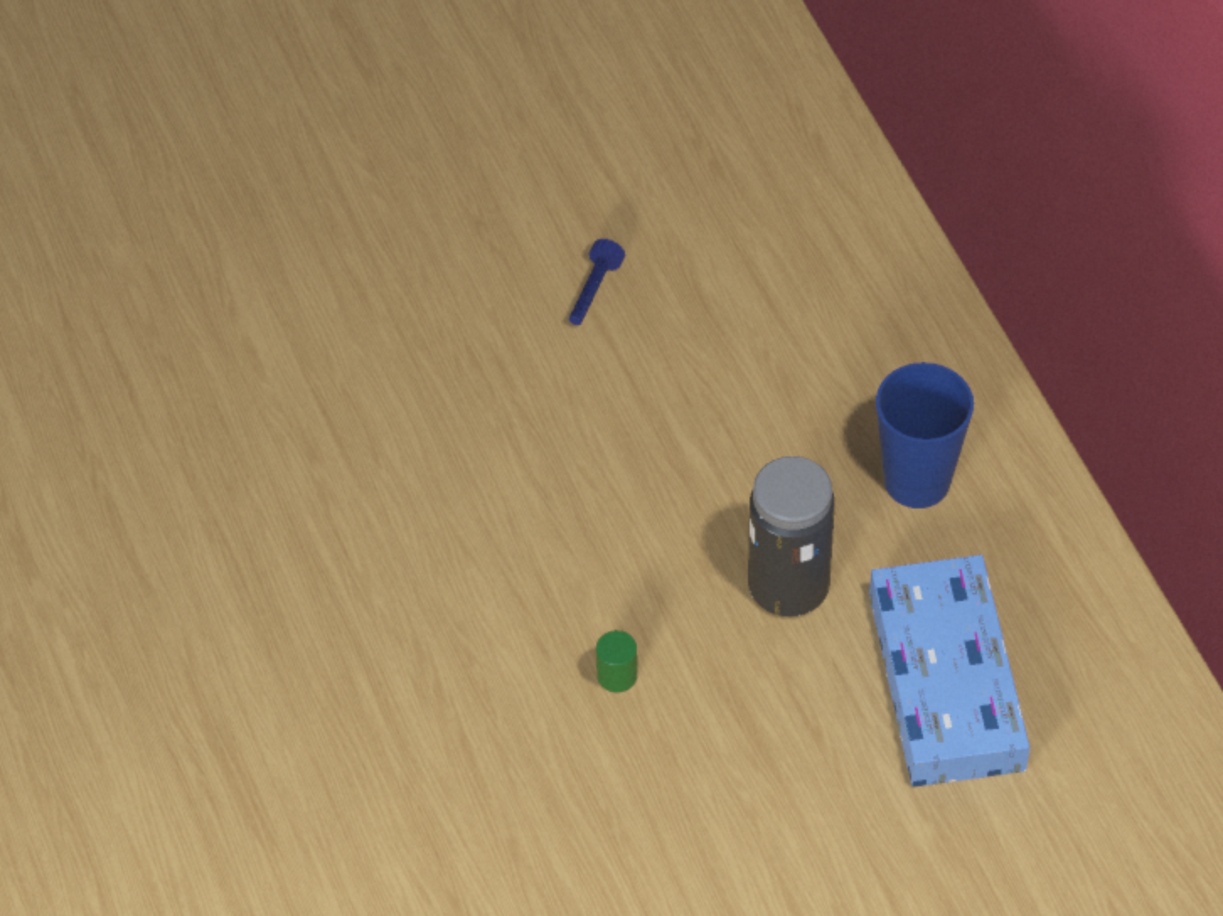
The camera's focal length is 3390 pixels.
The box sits 257 cm from the camera.
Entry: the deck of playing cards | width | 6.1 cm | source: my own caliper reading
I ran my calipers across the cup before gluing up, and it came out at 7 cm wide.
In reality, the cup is 7 cm wide.
